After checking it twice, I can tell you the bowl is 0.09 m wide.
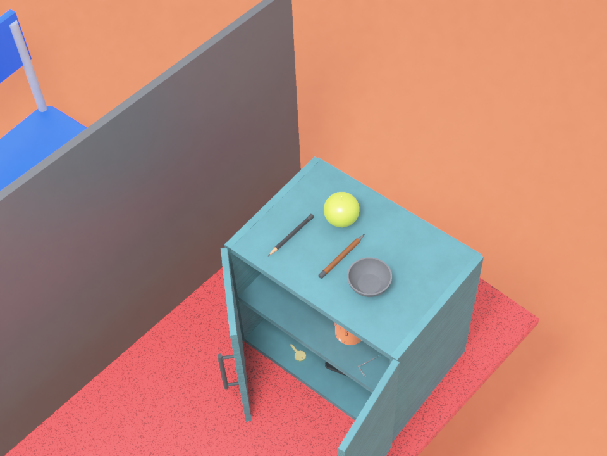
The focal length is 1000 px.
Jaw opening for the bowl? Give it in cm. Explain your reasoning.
Actual size ≈ 9.0 cm (given)
There's nothing to calculate: the width is 9.0 cm.
